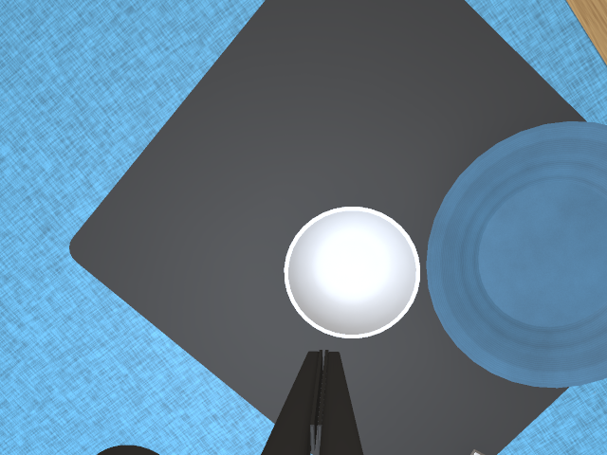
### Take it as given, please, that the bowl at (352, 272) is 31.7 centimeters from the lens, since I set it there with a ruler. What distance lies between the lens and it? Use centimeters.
31.7 centimeters

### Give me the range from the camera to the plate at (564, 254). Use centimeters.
30.1 centimeters

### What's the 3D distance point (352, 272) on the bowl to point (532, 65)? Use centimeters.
18.6 centimeters

